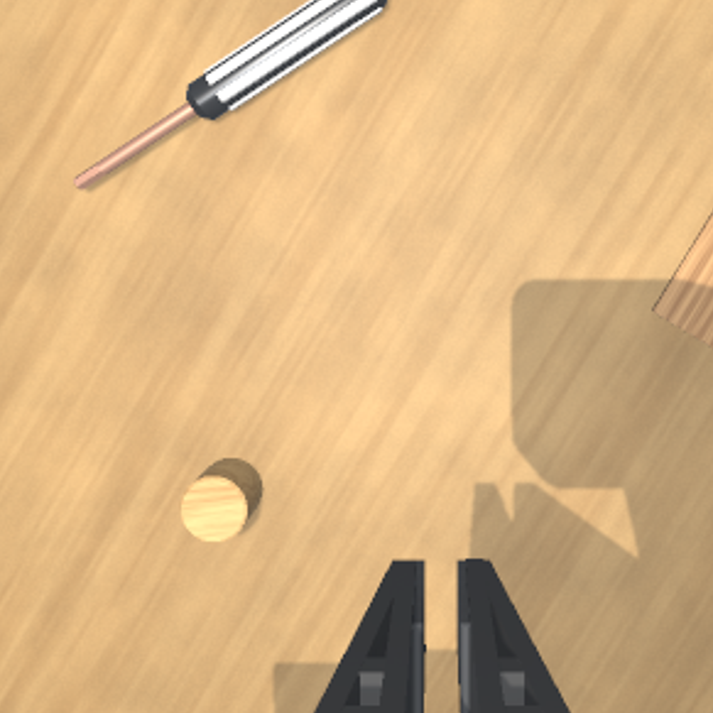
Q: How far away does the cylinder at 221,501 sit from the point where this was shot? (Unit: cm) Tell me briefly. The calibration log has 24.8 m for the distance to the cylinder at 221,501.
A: Roughly 24.8 cm. The 24.8 m figure must have the wrong number or unit.
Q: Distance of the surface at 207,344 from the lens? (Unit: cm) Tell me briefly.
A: Approximately 26.3 cm.
